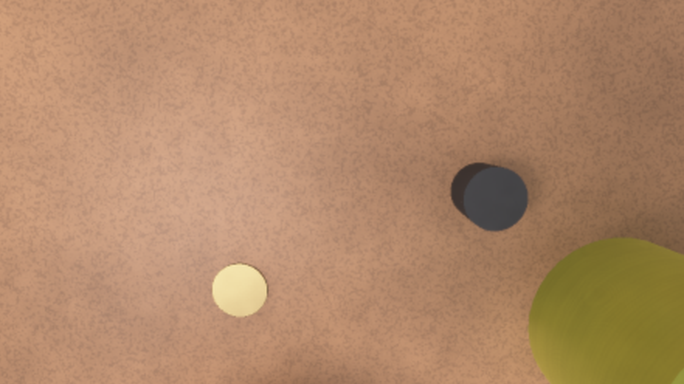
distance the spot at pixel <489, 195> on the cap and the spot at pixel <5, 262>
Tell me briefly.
Looks like 20 centimeters.
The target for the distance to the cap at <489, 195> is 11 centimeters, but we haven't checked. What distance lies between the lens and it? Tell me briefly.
Estimated at 19 centimeters.
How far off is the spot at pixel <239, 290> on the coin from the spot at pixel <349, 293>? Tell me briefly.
Approximately 5 centimeters.
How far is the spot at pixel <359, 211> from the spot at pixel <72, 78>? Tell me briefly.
About 13 centimeters.
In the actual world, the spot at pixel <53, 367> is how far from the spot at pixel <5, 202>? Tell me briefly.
It comes to 7 centimeters.
